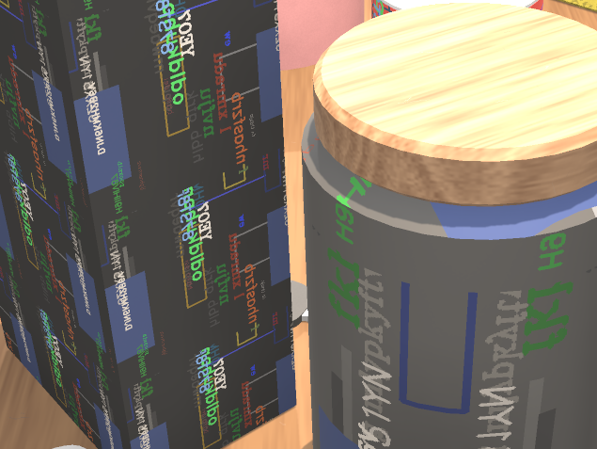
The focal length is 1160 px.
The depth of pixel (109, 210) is 31 cm.
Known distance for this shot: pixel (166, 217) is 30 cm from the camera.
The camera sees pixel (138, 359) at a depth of 32 cm.
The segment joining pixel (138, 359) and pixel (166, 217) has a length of 4 cm.
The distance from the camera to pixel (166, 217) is 30 cm.
